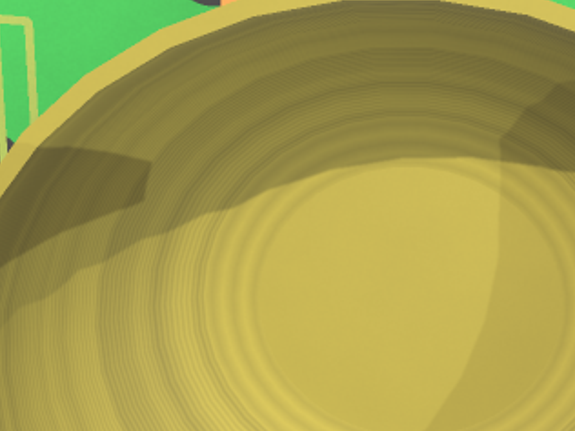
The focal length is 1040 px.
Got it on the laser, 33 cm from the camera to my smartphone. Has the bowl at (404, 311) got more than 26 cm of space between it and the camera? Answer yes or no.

no

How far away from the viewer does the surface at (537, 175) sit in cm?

20

